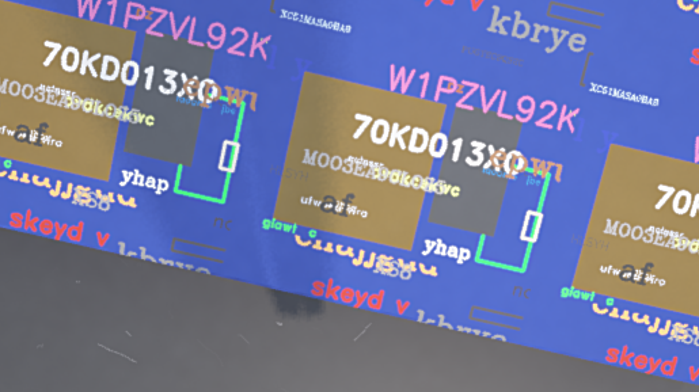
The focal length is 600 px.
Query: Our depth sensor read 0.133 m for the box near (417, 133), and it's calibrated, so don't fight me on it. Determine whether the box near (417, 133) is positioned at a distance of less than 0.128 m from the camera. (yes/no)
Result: no
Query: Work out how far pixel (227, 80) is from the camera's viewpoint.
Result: roughly 0.134 m
